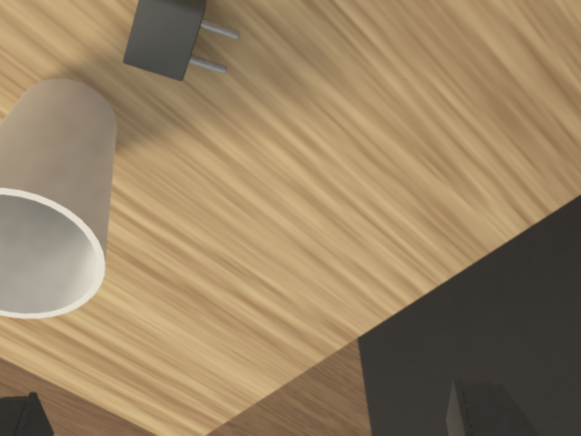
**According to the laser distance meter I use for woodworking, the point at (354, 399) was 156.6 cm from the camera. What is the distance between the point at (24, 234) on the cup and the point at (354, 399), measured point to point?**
132.1 cm.

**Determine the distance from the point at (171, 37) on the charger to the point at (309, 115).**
8.5 cm.

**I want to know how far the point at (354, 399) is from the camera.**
156.6 cm.

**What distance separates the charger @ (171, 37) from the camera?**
31.9 cm.

